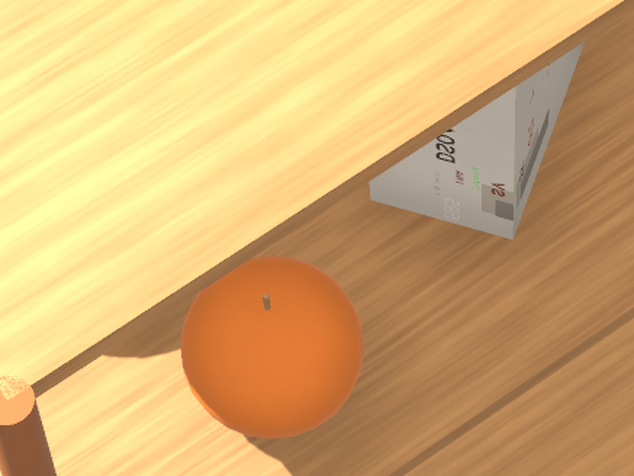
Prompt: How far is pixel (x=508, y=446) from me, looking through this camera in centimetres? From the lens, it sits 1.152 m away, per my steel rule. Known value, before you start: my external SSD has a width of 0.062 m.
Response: From what you told me, 115.2 centimetres.

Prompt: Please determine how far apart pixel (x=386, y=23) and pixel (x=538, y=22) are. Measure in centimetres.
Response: 3.9 centimetres

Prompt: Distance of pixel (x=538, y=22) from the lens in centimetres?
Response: 80.4 centimetres.

